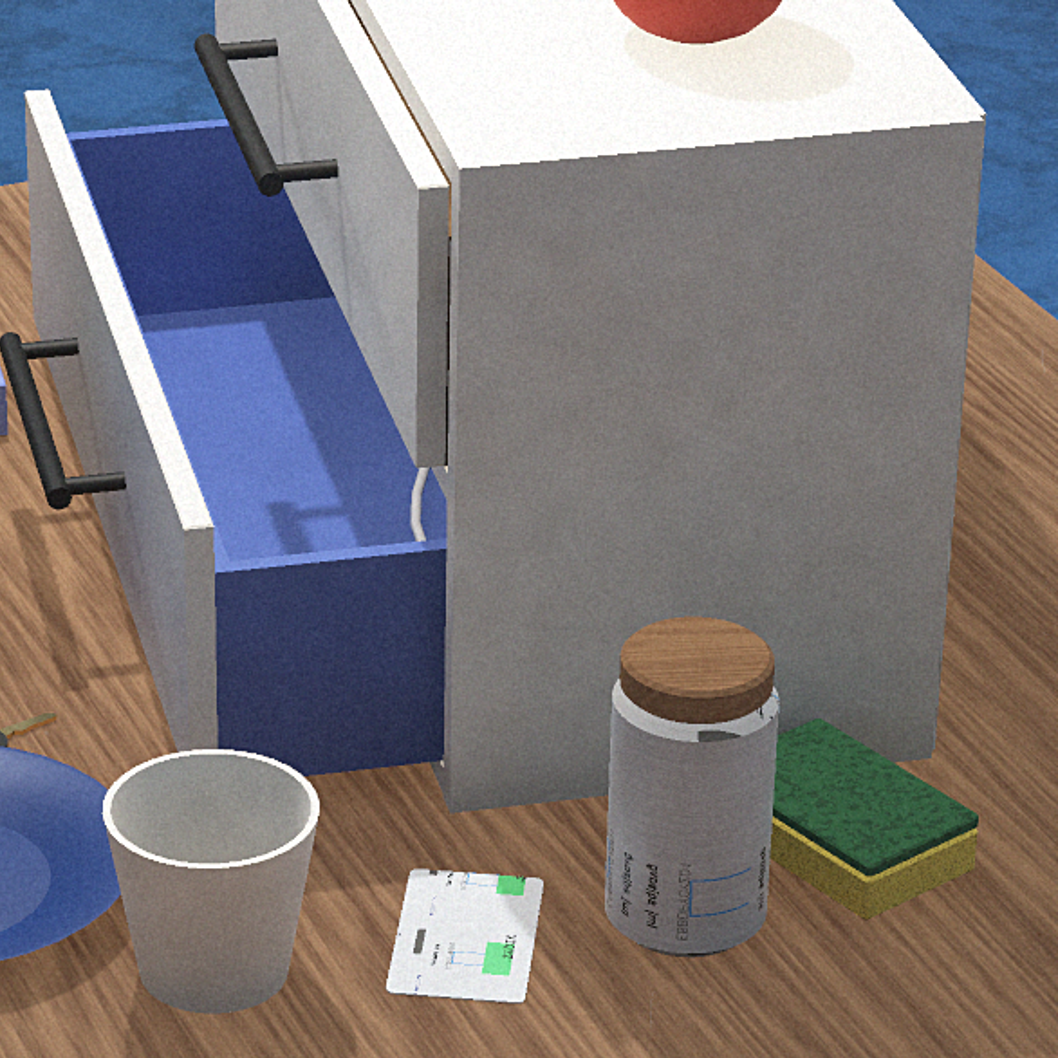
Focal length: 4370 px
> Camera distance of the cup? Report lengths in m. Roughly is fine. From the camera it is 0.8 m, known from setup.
0.8 m.
